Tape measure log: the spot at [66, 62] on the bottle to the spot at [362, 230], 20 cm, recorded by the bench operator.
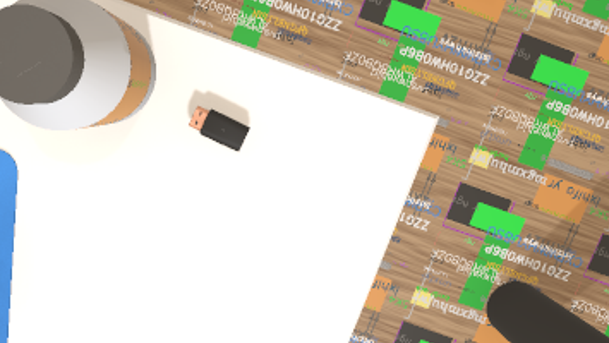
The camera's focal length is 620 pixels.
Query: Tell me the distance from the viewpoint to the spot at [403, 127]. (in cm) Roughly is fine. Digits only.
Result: 36
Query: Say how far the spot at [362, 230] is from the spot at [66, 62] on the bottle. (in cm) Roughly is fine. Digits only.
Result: 20
